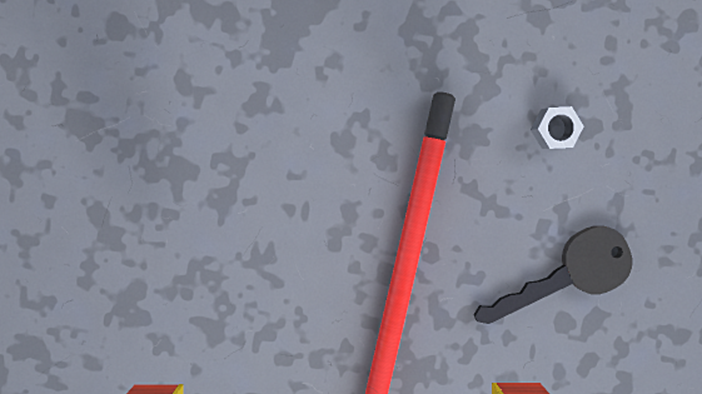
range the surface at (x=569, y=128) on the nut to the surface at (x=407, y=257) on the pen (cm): 7
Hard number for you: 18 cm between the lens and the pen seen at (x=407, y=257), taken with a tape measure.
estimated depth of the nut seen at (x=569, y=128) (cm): 18
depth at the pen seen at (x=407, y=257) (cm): 18
